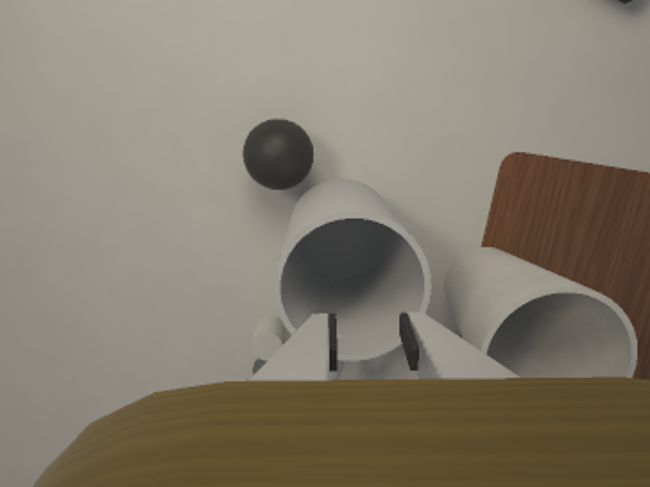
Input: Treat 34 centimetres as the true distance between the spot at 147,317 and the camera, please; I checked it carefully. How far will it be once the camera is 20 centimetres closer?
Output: That comes to 14 centimetres.
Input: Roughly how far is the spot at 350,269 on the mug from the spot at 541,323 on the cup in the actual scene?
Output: I get 12.4 centimetres.
